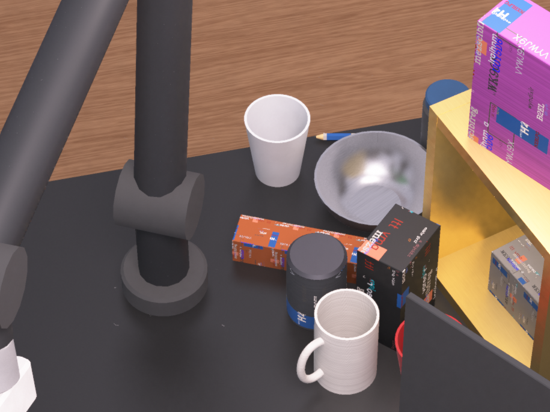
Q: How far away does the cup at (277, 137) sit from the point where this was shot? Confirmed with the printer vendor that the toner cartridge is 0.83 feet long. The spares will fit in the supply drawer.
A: ~9.9 feet
